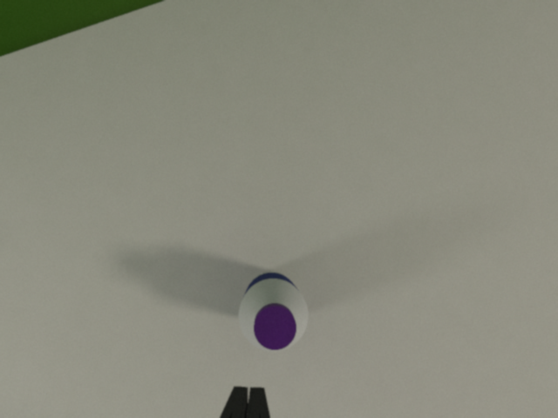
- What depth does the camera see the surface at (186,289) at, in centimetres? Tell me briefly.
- Roughly 38.5 centimeters.
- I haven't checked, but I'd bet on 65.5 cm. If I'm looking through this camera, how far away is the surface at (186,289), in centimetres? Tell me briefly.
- Somewhere near 38.5 centimeters.
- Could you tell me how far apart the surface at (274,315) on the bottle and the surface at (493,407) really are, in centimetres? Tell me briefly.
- Estimated: 31.3 centimeters.
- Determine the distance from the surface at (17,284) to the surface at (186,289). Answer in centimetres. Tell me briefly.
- 18.2 centimeters or so.
